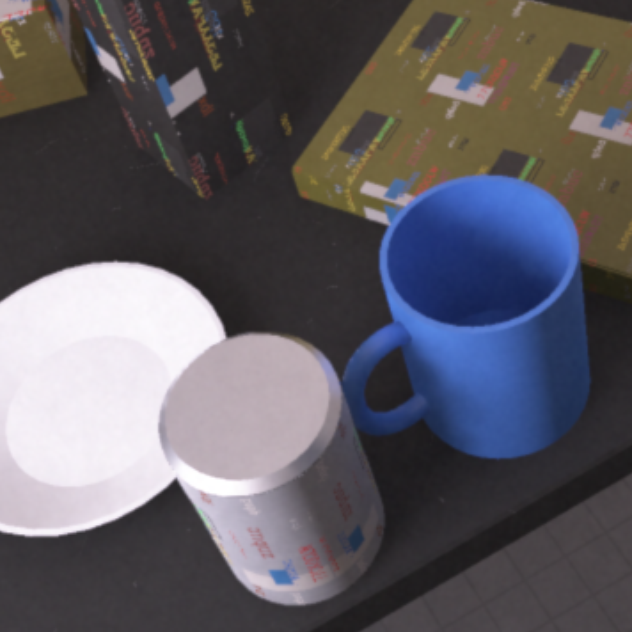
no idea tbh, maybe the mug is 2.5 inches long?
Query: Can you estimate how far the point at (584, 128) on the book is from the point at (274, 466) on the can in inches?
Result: about 11.1 inches
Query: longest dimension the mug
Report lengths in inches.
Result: about 5.1 inches
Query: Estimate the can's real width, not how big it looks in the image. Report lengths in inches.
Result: about 2.7 inches
